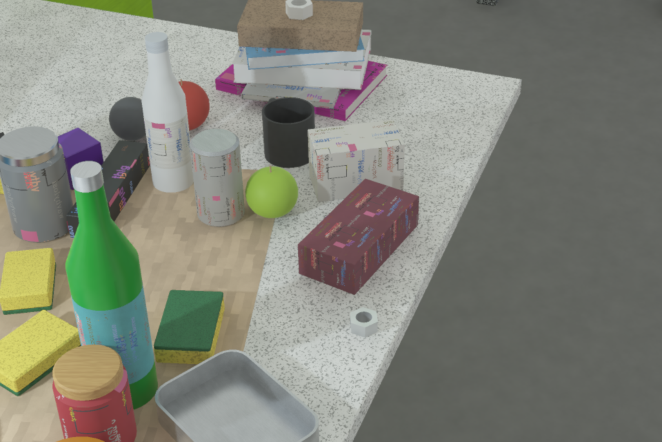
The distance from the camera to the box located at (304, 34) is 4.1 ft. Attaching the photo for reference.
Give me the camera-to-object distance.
Based on your figure, 4.1 ft.

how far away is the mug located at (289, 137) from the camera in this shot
It's 3.8 ft away.

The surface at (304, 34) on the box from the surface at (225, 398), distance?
Straight line: 1.6 ft.

